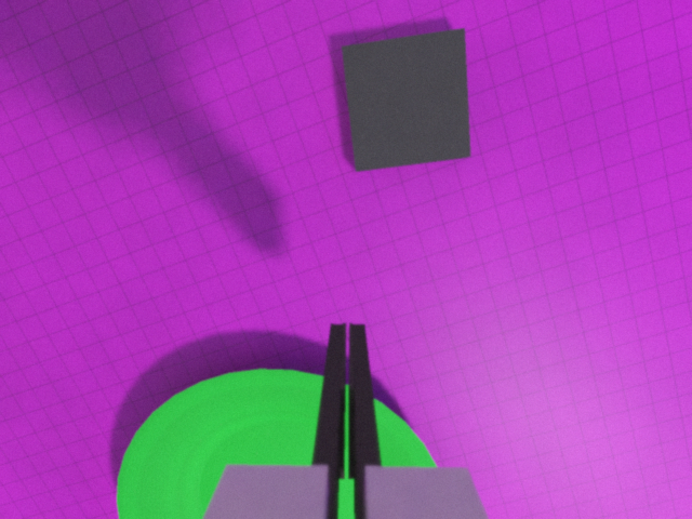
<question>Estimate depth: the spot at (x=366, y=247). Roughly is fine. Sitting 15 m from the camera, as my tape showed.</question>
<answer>I think there's been a mix-up: it looks like 15 cm, not 15 m.</answer>
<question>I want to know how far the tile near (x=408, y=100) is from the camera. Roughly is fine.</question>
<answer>Approximately 13 cm</answer>
